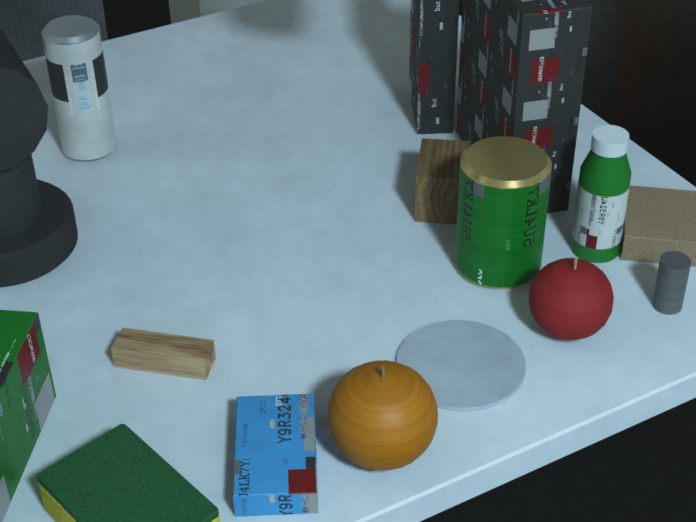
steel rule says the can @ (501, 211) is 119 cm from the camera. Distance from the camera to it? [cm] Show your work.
Distance ≈ 119.0 cm (your figure)
So the depth is 119.0 cm.
